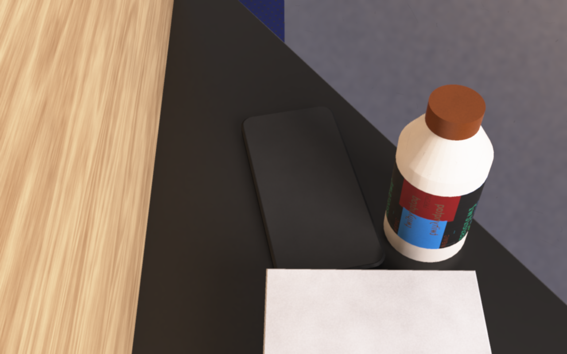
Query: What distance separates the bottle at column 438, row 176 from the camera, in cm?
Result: 36.3 cm.
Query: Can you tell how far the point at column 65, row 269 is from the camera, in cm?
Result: 27 cm.
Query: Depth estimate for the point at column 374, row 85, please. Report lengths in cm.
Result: 100.3 cm.
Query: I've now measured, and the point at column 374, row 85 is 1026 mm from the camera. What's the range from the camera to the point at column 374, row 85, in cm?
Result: 102.6 cm.
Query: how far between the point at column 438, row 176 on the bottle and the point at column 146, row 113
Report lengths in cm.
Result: 21.2 cm.
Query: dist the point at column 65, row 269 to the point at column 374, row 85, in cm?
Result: 80.6 cm.
